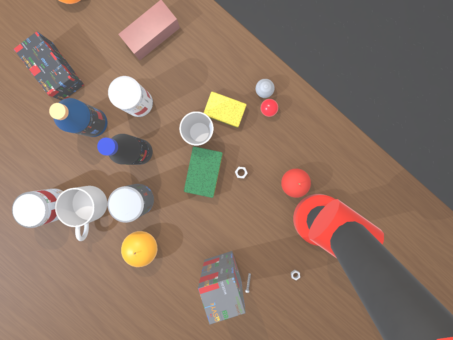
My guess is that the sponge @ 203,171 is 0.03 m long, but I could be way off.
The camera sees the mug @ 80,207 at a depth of 0.82 m.
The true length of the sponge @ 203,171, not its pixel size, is 0.1 m.
